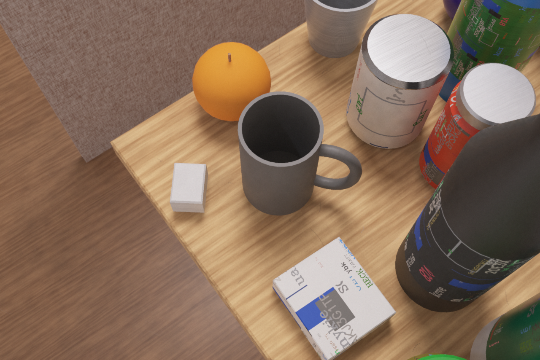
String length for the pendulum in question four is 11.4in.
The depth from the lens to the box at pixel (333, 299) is 19.2in.
